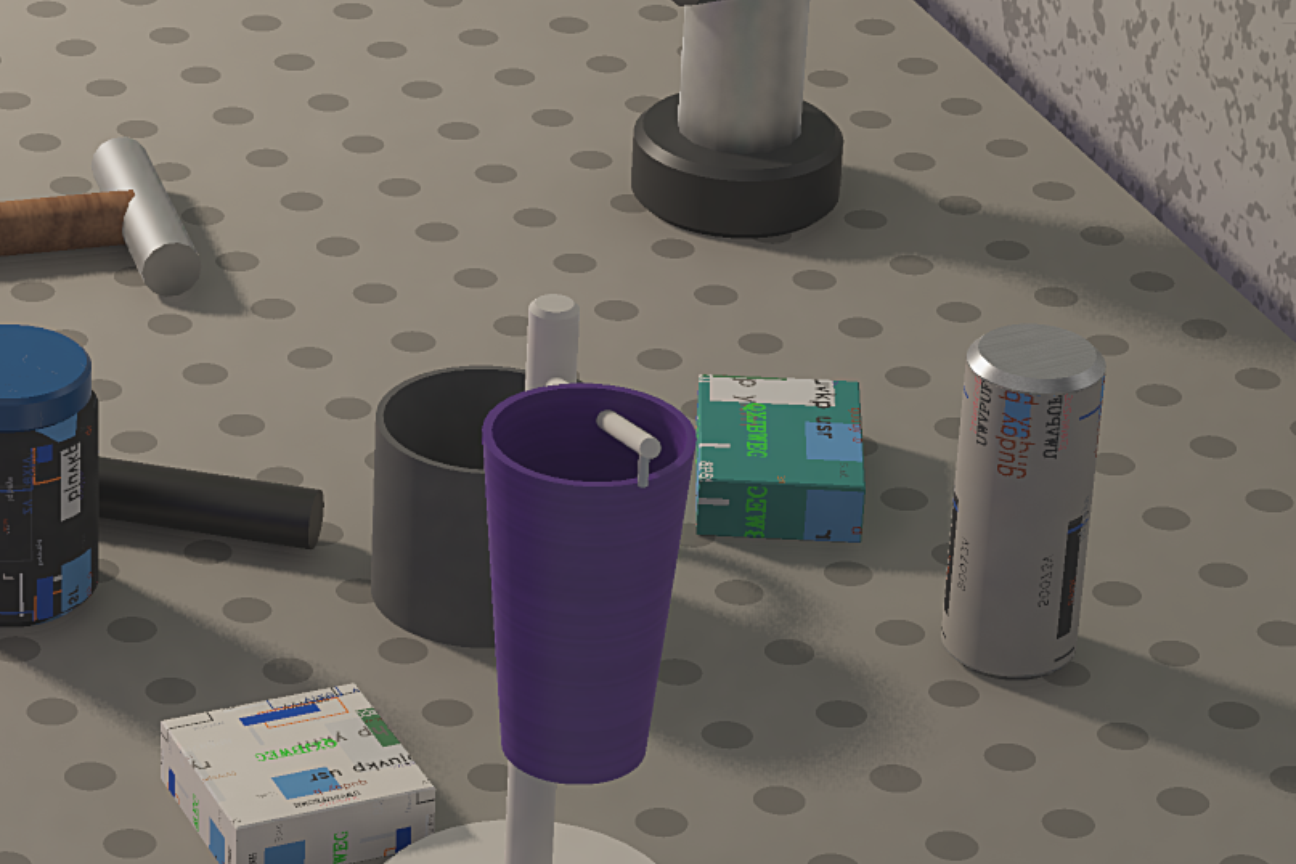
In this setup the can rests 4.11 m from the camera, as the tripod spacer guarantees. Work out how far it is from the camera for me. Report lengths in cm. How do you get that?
Depth = 411.0 cm (as stated)
No estimate is needed, so the answer is 411.0 cm.
